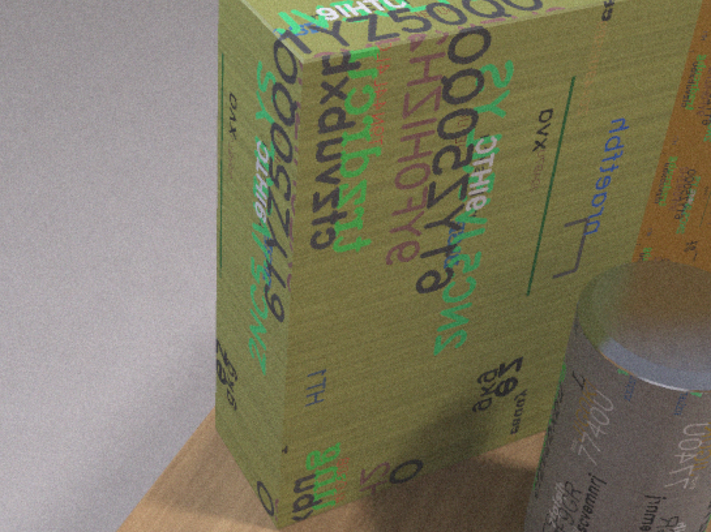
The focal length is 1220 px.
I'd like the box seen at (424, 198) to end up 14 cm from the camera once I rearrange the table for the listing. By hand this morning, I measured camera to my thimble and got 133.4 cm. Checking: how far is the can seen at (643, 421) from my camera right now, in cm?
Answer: That's 39.9 cm.
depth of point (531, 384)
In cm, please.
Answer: Estimated at 50.6 cm.
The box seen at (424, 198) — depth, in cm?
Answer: I'd say 40.9 cm.
